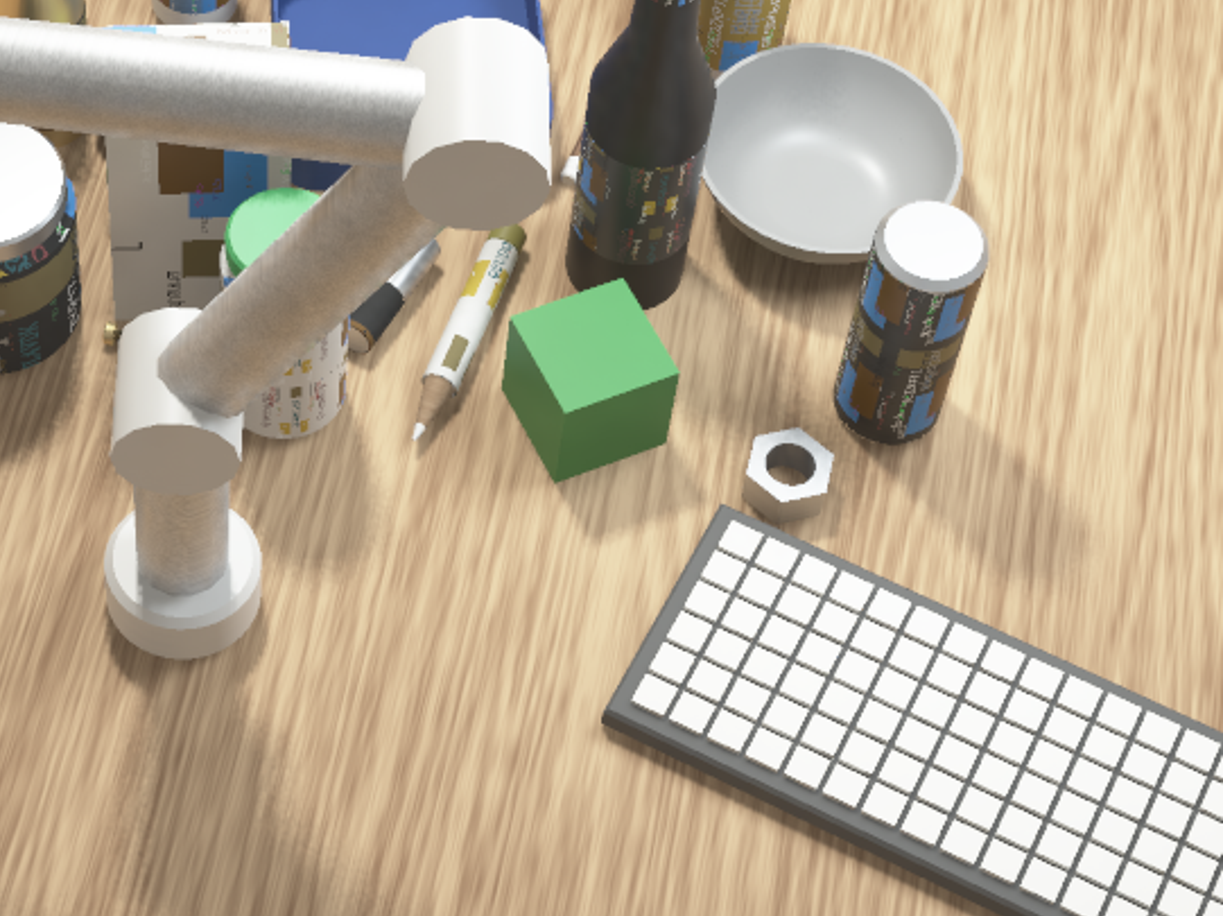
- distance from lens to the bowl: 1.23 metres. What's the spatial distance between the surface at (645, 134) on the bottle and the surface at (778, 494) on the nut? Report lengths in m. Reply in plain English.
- I get 0.14 metres.
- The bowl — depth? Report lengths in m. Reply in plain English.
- 1.23 metres from the camera.
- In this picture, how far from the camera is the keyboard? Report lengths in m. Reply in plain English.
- The camera is 1.07 metres from the keyboard.
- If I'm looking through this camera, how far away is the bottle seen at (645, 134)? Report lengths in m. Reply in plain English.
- The camera is 1.1 metres from the bottle seen at (645, 134).
